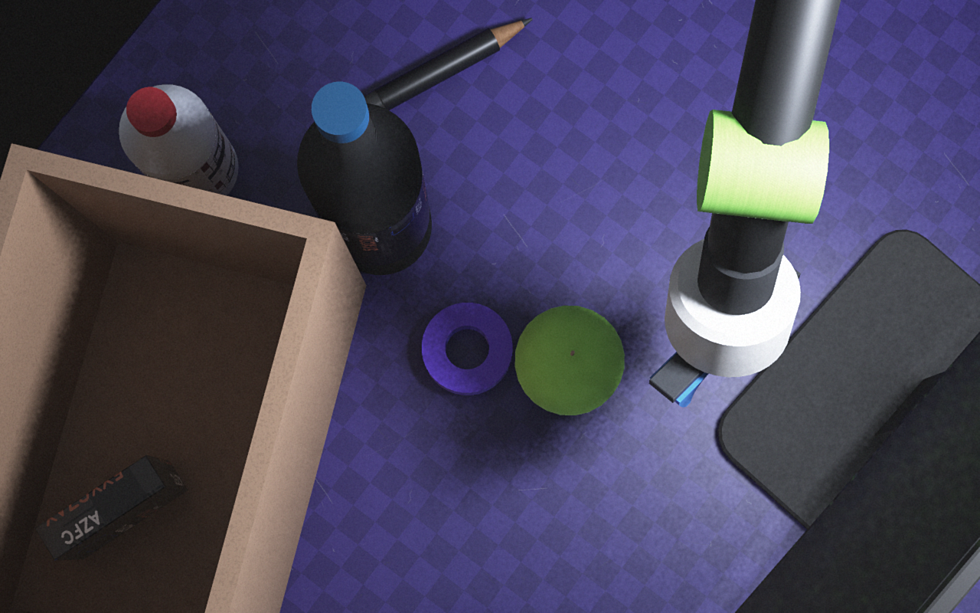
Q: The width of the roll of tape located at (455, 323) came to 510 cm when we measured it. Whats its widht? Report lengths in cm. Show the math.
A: 510 cm can't be right, so I'll go by the picture.
Depth ≈ 106.4 cm
Edge pixels: (422, 349), (511, 349)
Apparent size = 511 - 422 = 89 px
Focal length ≈ 1470 px
Real size = depth × apparent size / focal length = 106.4 × 89 / 1470 = 6.4 cm
